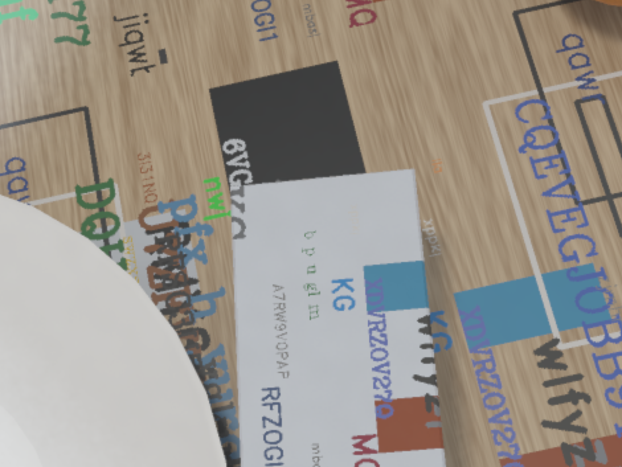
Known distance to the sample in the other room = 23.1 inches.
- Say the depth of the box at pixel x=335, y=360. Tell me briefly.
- Roughly 16.2 inches from the viewpoint.
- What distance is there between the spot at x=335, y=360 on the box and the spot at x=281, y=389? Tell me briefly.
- About 0.7 inches apart.
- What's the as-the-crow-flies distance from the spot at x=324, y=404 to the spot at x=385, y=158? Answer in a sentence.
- I get 4.4 inches.
